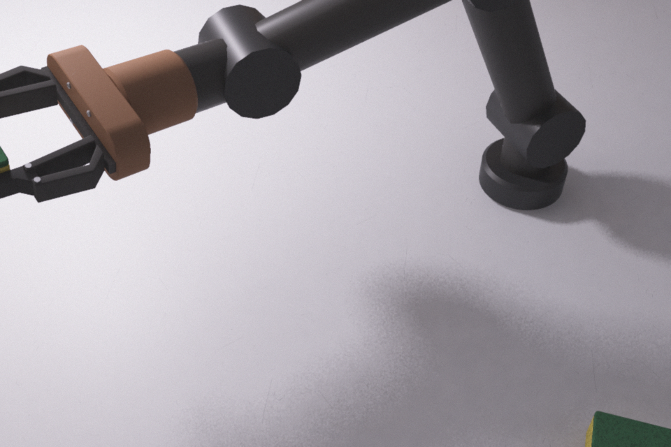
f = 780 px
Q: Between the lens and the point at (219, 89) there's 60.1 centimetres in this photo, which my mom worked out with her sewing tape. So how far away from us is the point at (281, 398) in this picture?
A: 62.7 centimetres
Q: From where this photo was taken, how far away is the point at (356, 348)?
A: 66.1 centimetres
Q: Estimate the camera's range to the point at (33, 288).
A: 70.7 centimetres
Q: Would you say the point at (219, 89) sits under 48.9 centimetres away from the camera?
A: No
